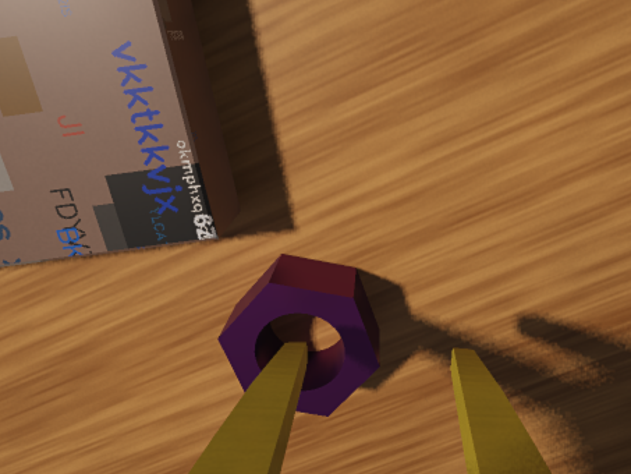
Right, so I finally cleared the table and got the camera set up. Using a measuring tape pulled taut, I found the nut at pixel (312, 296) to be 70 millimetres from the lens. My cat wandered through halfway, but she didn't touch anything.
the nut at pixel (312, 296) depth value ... 70 millimetres
